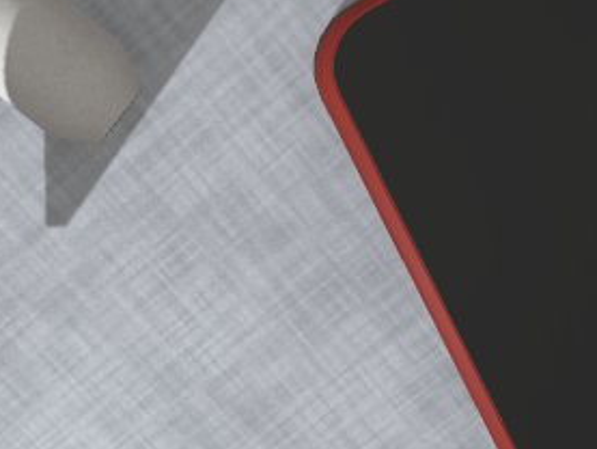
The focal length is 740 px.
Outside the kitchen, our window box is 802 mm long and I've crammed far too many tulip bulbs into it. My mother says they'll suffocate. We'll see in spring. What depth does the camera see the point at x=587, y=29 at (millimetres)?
124 mm.
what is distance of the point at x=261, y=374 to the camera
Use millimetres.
136 mm.
